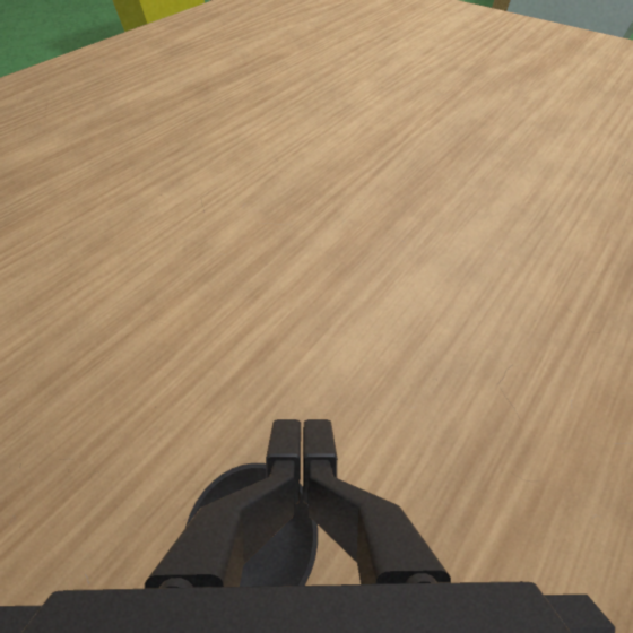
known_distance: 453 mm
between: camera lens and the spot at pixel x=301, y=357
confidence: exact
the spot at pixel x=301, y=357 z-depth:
453 mm
